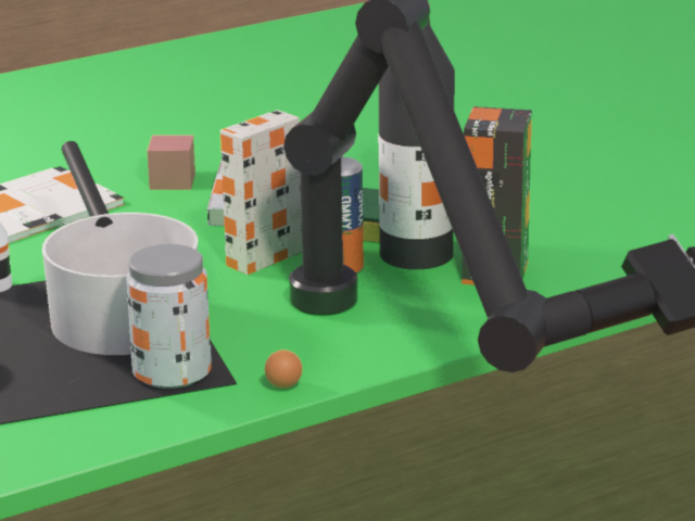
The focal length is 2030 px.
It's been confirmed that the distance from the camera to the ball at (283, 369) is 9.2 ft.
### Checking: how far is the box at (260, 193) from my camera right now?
Depth: 10.3 ft.

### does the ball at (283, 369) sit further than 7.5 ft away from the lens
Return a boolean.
True

